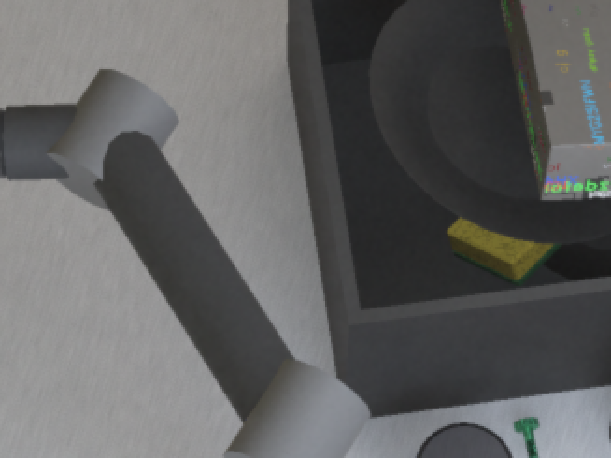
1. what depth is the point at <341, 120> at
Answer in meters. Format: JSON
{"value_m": 3.55}
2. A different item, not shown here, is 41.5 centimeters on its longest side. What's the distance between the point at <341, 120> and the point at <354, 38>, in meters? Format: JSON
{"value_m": 0.07}
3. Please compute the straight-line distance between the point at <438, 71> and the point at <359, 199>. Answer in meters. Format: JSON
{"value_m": 0.19}
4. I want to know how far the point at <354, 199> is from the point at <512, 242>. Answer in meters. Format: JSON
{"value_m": 0.17}
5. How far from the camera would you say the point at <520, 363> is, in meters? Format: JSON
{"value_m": 3.4}
